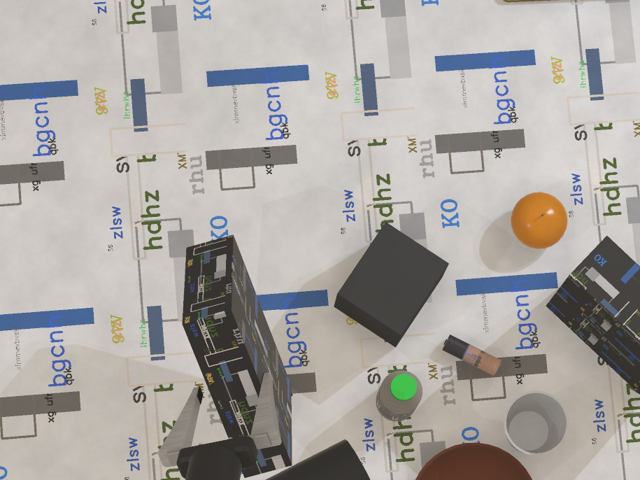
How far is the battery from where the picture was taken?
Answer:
10.3 feet
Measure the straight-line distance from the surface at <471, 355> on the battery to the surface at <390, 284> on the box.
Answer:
0.5 feet
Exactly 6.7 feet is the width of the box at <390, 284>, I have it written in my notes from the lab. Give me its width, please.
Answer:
6.7 feet can't be right. It looks like about 0.3 feet.
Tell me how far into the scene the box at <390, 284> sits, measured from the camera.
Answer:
10.1 feet
